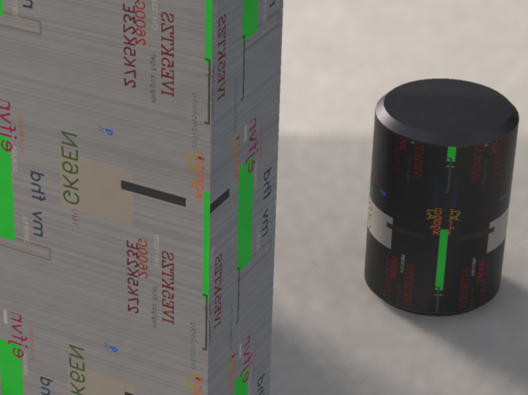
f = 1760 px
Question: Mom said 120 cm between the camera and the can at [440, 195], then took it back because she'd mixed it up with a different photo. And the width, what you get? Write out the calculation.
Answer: Depth ≈ 93.1 cm
Edge pixels: (369, 192), (509, 202)
Span in pixels = √((509 − 369)² + (202 − 192)²) = 140 px
Physical span = depth × span in pixels / focal length = 93.1 × 140 / 1760 = 7.4 cm
